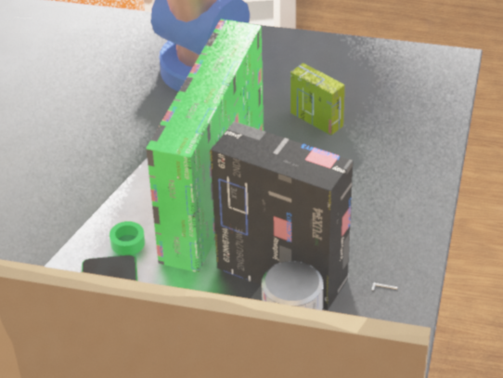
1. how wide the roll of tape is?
5cm
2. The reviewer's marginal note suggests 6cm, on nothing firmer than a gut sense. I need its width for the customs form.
5cm
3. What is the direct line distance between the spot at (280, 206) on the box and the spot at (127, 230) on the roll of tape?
28cm
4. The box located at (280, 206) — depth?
159cm
